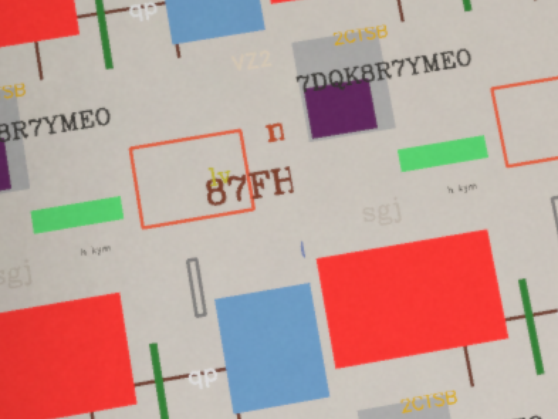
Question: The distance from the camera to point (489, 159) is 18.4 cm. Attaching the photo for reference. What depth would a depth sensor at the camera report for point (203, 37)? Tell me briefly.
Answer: The camera is 18.3 cm from point (203, 37).

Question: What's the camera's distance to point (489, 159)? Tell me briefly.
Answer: Depth: 18.4 cm.

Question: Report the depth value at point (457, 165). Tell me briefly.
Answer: 18.4 cm from the camera.

